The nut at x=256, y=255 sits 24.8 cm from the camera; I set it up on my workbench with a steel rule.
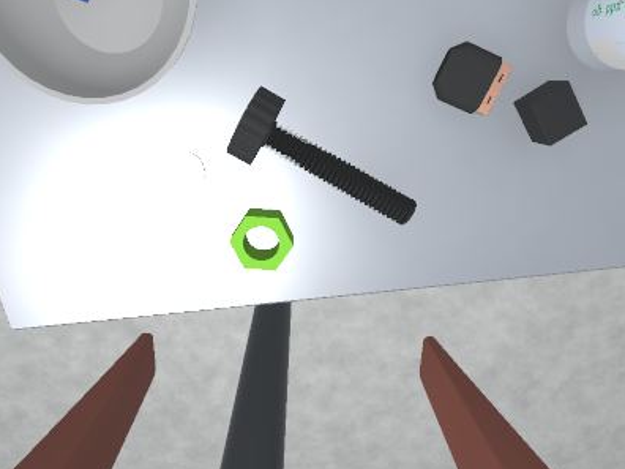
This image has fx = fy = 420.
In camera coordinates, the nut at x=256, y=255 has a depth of 24.8 cm.
